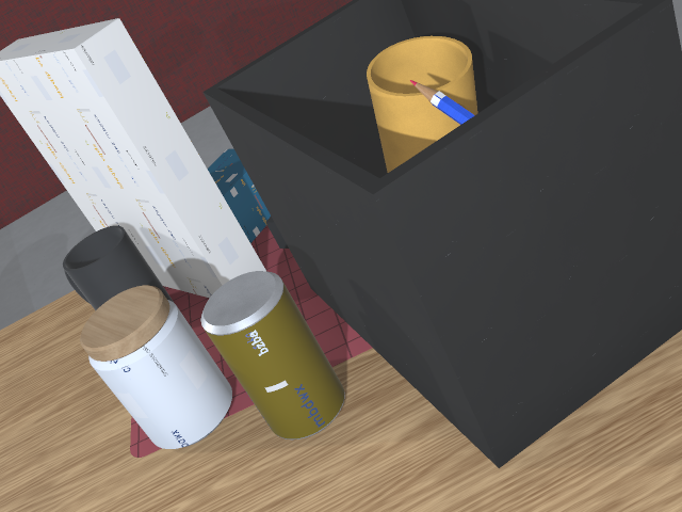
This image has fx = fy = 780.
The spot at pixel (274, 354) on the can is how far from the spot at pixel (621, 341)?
Roughly 23.2 cm

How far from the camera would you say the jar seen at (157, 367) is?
Roughly 59.4 cm

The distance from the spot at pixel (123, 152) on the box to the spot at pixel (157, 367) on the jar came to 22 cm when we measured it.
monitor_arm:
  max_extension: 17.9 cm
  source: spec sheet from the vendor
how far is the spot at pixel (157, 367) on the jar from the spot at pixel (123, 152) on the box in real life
22 cm

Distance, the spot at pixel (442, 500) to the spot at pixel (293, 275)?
Roughly 33 cm

